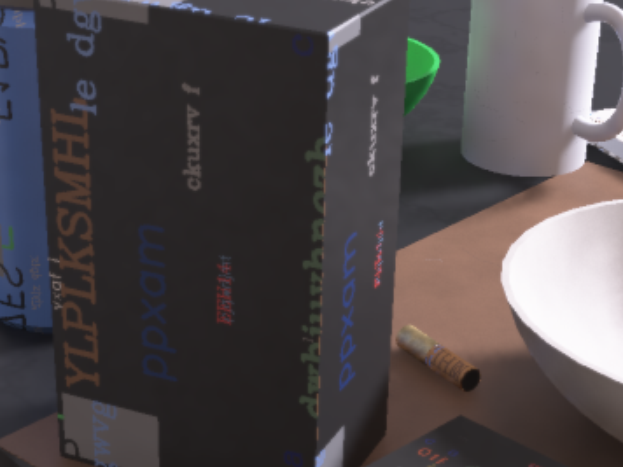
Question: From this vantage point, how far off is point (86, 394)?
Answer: 0.52 m.

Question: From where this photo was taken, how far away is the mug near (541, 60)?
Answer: 0.78 m.

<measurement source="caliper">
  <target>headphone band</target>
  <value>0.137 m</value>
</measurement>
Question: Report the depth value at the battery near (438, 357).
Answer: 0.595 m.

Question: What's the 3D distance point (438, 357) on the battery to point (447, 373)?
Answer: 0.009 m.

